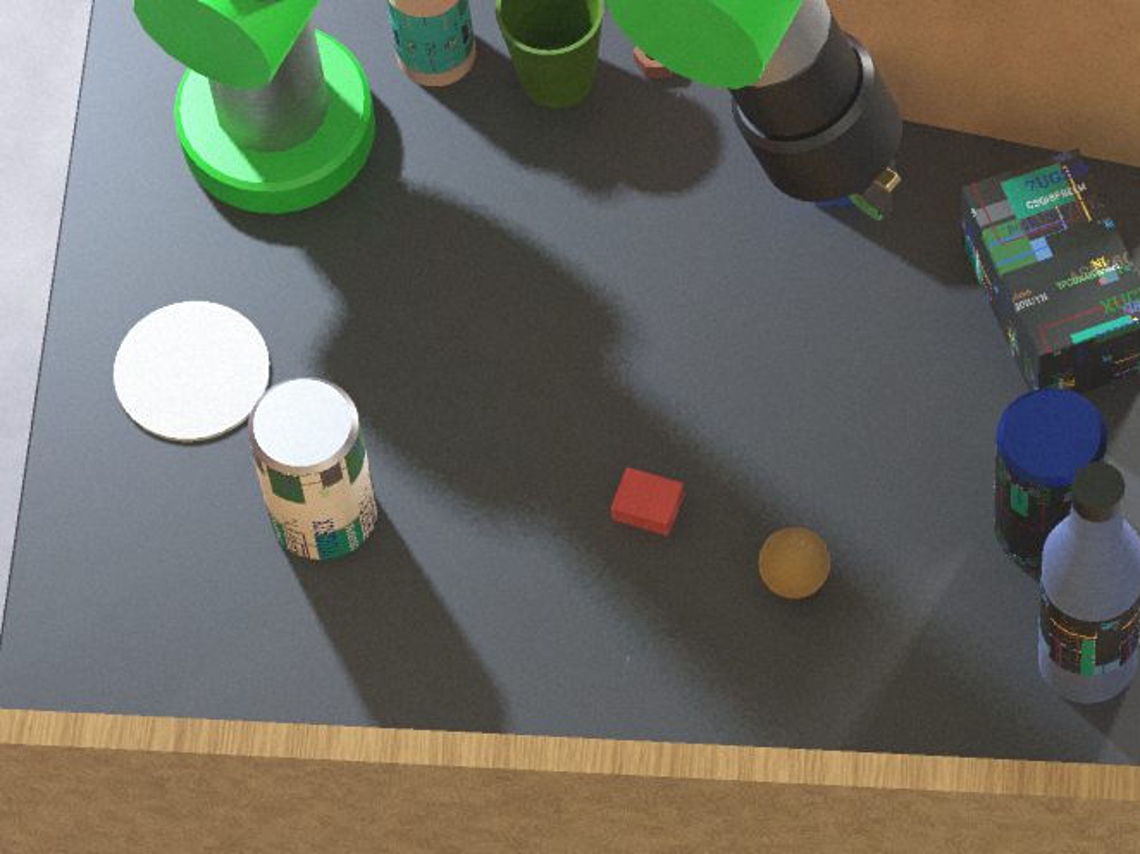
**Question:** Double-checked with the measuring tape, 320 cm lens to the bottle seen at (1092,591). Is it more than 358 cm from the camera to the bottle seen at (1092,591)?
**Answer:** No

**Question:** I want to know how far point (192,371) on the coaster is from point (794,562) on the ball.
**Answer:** 44 cm

